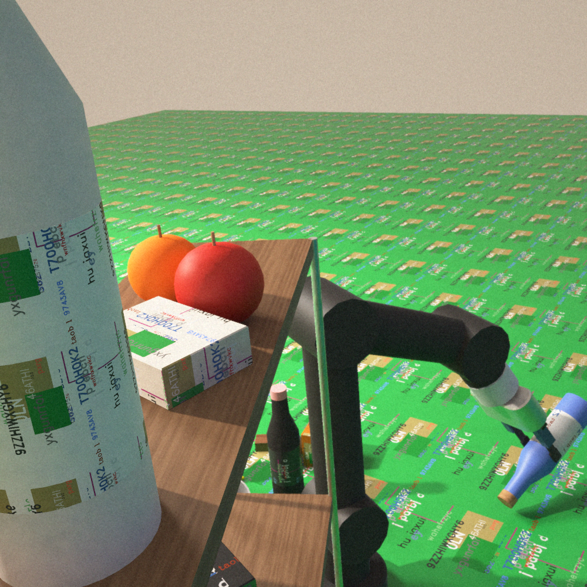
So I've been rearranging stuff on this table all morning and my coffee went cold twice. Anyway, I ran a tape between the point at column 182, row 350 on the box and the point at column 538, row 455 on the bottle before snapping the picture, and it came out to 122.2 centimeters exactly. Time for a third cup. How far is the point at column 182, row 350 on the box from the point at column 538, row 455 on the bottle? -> The stated value is 122.2 centimeters.
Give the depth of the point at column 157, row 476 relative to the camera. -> That's 44.4 centimeters.
